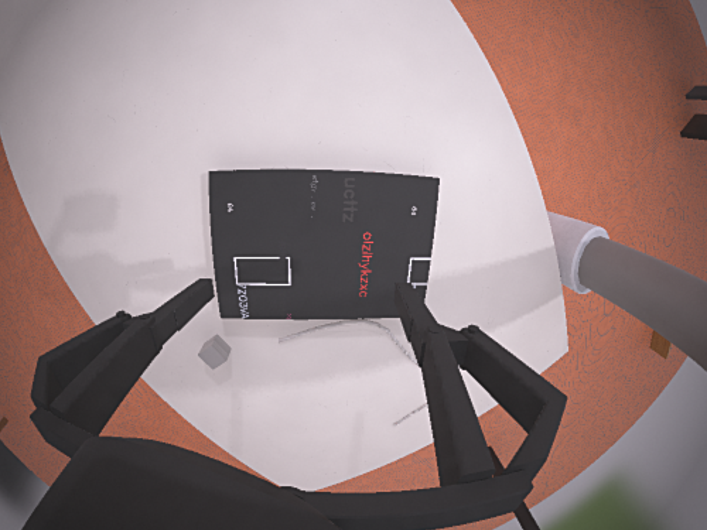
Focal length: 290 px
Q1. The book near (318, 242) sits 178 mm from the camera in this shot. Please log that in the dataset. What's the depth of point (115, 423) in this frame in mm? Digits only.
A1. 794

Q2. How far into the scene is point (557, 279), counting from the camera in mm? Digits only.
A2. 235

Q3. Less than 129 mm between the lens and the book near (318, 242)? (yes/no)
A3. No.

